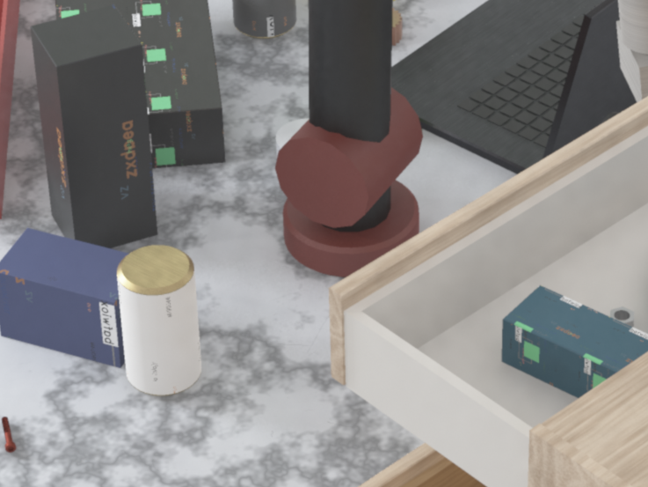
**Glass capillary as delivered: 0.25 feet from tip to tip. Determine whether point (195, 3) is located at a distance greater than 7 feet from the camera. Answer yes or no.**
yes

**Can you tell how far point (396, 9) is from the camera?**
9 feet

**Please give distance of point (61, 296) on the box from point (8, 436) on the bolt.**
0.4 feet

